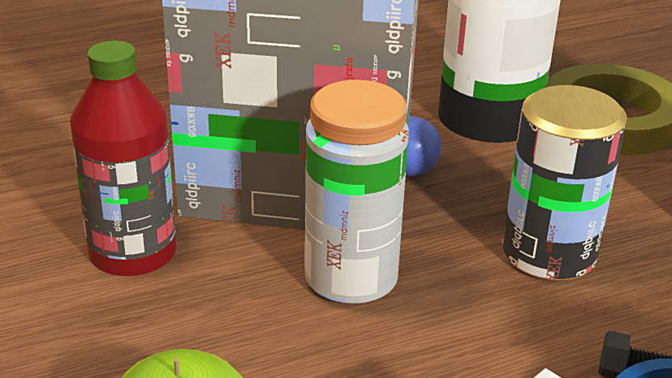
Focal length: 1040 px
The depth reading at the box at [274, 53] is 69.2 centimetres.
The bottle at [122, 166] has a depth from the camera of 67 centimetres.
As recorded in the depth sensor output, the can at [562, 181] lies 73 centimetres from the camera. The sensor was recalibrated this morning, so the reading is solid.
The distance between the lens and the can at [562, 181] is 73 centimetres.
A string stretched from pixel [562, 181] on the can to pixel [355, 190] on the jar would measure 14.9 centimetres.
